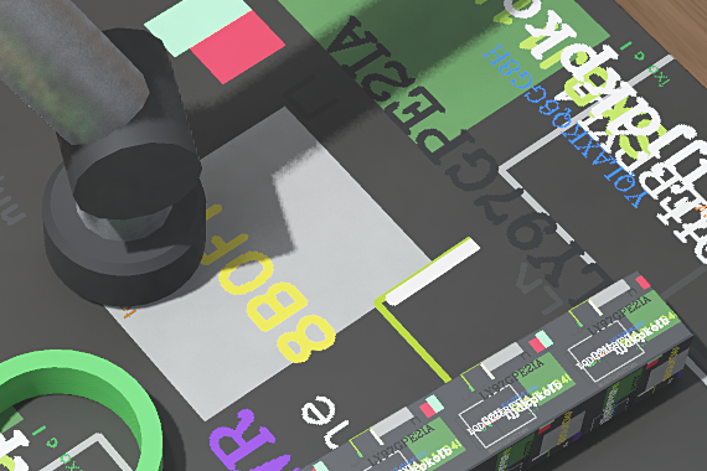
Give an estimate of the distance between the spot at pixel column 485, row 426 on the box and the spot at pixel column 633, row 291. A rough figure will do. Approximately 10 cm.
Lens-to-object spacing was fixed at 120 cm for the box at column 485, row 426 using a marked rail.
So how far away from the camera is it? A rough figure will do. 120 cm.
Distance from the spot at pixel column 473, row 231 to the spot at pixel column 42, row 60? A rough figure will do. Approximately 27 cm.
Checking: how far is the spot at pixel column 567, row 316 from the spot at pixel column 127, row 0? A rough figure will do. Approximately 28 cm.
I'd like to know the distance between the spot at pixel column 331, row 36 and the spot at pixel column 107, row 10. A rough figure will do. Approximately 11 cm.
